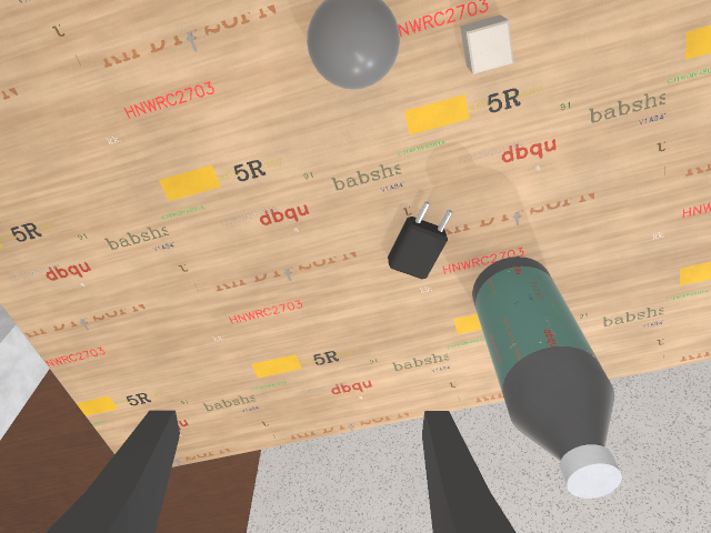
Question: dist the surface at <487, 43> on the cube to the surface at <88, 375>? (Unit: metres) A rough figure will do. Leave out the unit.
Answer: 0.45

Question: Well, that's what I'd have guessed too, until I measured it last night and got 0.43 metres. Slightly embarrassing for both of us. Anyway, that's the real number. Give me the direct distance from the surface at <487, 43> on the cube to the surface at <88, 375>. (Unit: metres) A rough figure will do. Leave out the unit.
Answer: 0.43

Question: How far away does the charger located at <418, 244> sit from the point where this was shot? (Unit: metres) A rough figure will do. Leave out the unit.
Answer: 0.41

